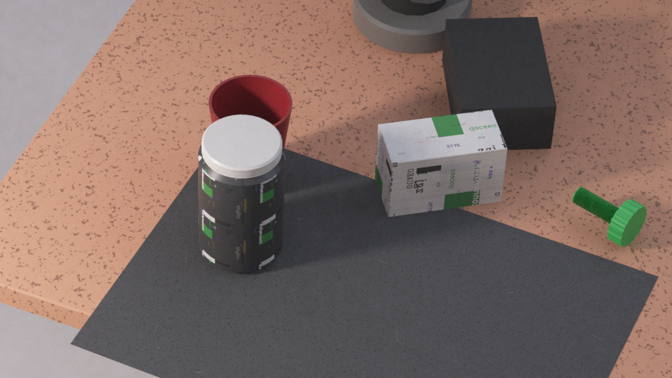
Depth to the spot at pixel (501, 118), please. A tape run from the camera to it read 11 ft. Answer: 11 ft.
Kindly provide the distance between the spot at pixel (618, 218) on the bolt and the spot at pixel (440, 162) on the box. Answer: 0.8 ft.
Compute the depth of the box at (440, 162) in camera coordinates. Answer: 10.6 ft.
